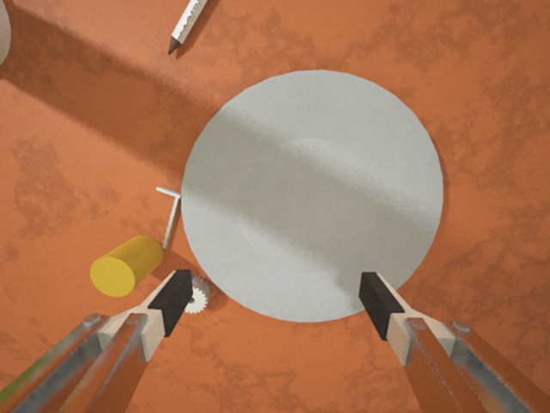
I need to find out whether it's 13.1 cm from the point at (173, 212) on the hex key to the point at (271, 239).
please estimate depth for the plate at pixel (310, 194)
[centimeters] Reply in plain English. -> The plate at pixel (310, 194) sits 22 cm from the camera.
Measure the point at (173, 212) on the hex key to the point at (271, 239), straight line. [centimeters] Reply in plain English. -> A straight line from the point at (173, 212) on the hex key to the point at (271, 239) would be 10.5 cm long.
